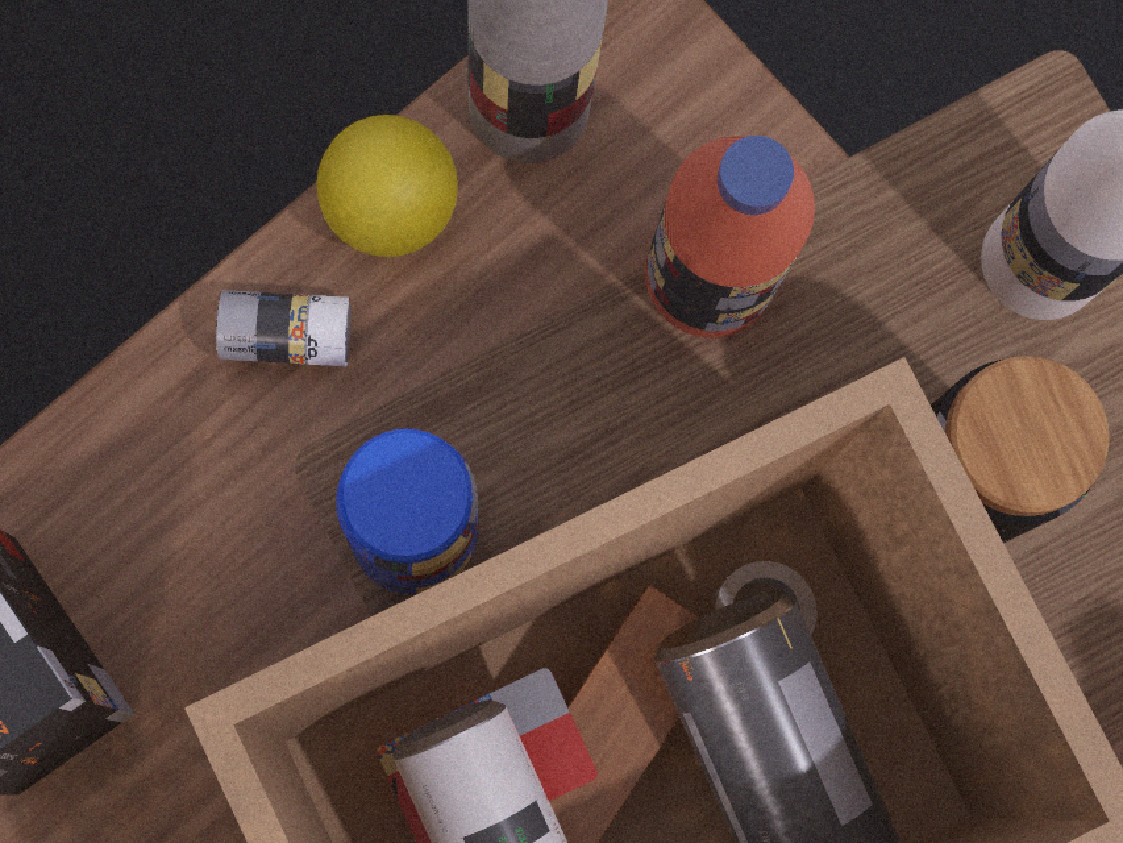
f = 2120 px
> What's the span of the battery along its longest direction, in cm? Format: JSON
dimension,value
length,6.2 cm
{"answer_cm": 6.2}
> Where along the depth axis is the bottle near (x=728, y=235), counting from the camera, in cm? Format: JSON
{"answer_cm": 88.8}
